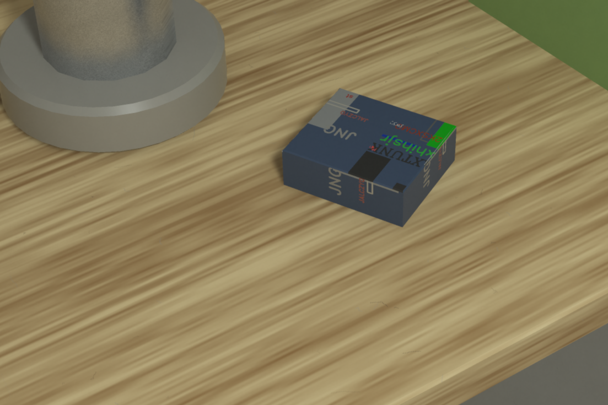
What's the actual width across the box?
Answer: It measures about 8.6 cm.
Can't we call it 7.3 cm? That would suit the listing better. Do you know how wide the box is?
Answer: 8.6 cm
